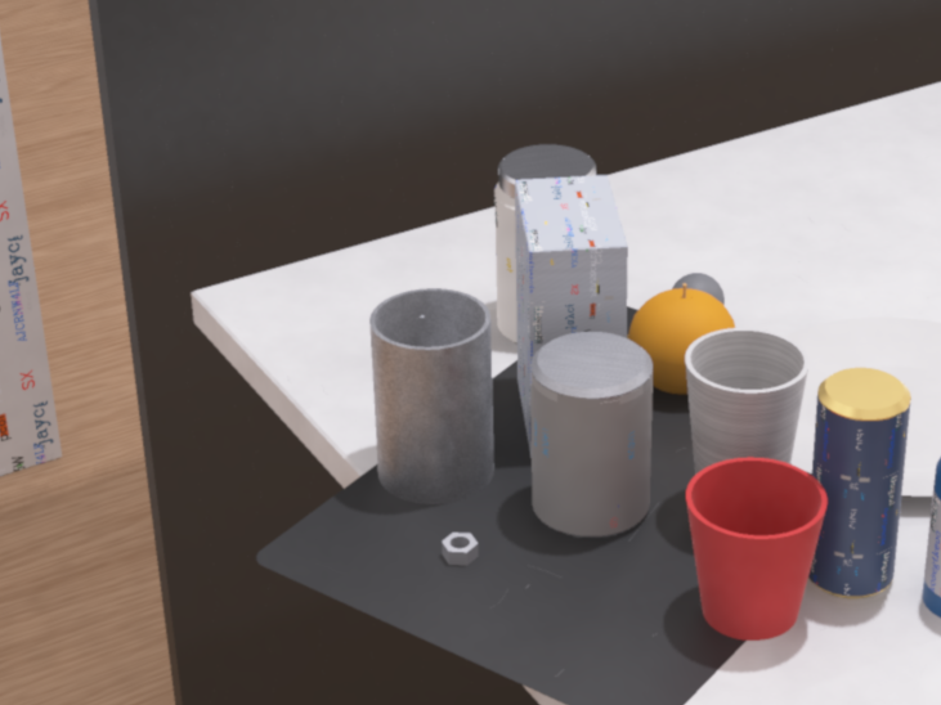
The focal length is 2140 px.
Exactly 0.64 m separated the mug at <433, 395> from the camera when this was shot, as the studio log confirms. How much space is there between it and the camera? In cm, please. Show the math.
Depth ≈ 64.0 cm (as stated)
There's nothing to calculate: the depth is 64.0 cm.
